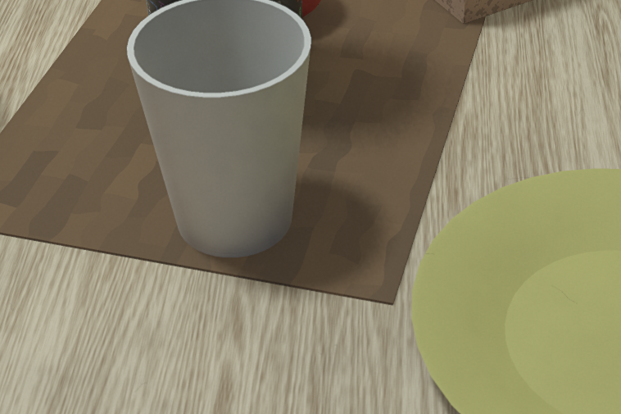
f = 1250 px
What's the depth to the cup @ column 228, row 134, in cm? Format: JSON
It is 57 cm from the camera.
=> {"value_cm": 57}
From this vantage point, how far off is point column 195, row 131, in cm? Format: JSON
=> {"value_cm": 57}
